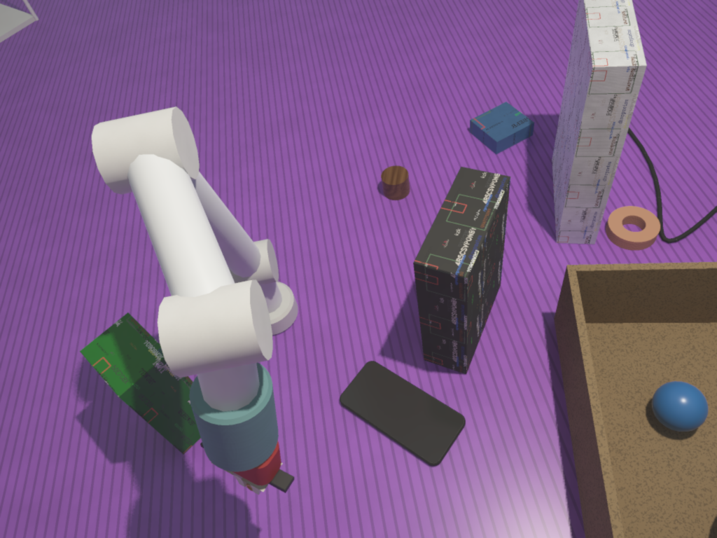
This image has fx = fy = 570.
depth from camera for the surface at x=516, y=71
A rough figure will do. 110 centimeters
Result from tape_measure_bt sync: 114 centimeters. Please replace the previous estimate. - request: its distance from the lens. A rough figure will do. 114 centimeters
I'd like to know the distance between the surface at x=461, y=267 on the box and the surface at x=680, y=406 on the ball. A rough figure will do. 30 centimeters
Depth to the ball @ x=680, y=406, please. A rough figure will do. 64 centimeters
